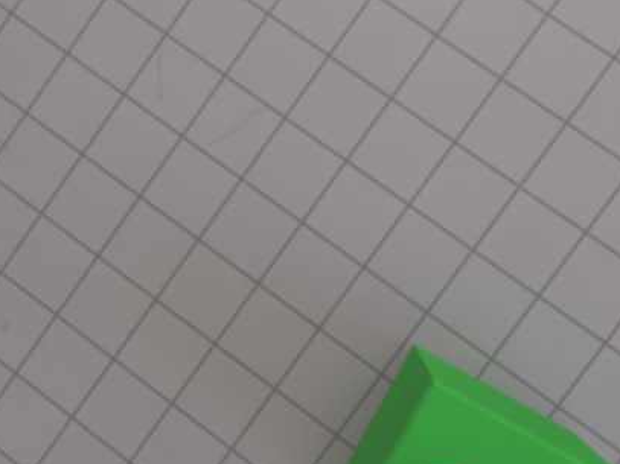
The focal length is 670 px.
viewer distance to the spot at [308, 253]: 15.9 cm
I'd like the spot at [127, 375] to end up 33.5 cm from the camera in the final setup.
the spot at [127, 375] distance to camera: 16.2 cm
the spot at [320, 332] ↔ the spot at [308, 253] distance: 1.9 cm
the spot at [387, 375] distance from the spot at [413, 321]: 1.4 cm
